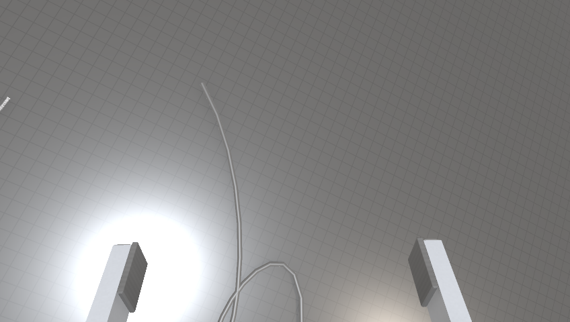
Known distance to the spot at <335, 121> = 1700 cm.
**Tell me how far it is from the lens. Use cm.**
It looks closer to 42.6 cm, so I'd double-check that 1700 cm.

